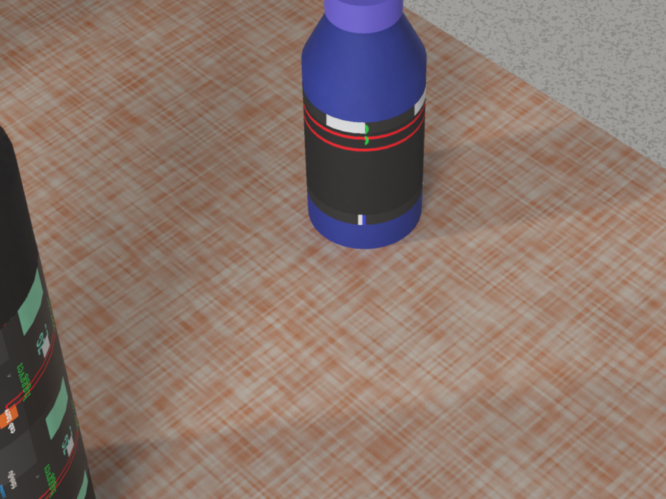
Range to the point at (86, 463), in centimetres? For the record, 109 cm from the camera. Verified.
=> 109 cm
